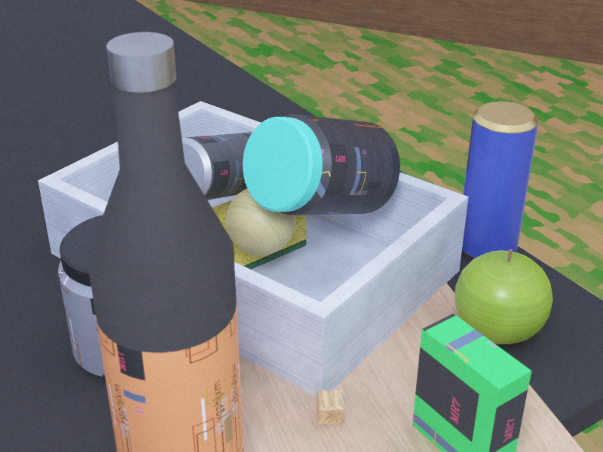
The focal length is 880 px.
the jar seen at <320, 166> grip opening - 7.4 cm
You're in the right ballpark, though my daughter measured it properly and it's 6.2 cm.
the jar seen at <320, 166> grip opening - 6.2 cm
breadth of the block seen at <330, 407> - 1.6 cm
